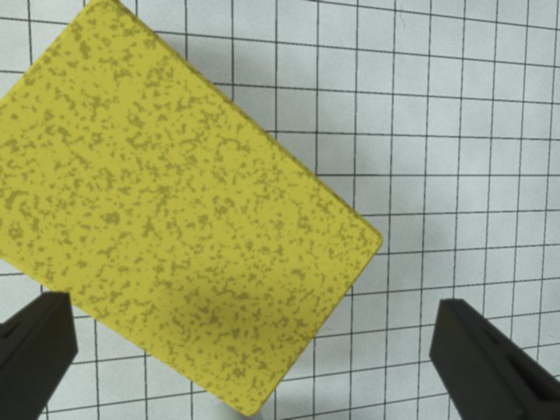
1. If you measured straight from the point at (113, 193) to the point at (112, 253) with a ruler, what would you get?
17 millimeters
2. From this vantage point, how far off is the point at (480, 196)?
197 millimeters
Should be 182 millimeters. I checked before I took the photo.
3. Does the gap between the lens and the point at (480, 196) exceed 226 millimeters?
no
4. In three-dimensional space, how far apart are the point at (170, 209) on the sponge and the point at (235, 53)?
64 millimeters
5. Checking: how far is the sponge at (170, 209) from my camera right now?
116 millimeters
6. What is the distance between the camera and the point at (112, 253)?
113 millimeters
